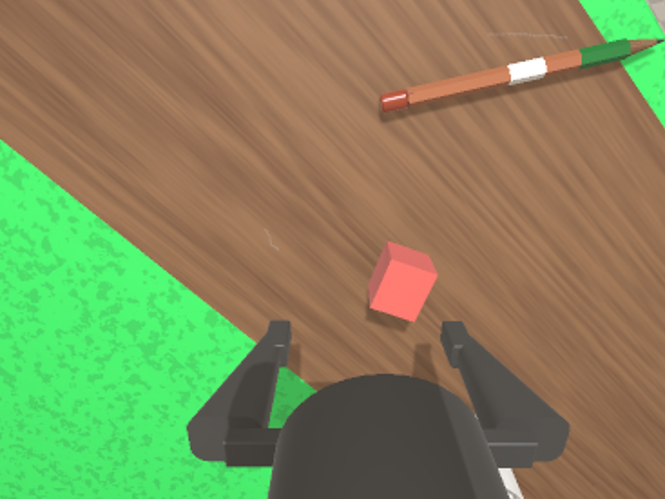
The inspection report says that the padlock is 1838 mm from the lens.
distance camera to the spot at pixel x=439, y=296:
227 mm
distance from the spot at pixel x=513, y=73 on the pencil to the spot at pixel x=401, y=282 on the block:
99 mm
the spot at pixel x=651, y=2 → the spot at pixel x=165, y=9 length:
914 mm
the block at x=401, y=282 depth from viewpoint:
198 mm
